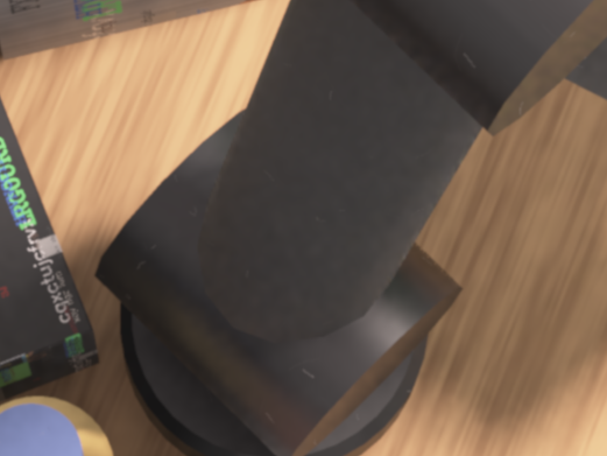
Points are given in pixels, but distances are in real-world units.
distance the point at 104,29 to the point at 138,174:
1.9 inches
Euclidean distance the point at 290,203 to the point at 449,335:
9.1 inches
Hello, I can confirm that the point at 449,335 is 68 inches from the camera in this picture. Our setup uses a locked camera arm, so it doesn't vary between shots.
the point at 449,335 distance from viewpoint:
68 inches
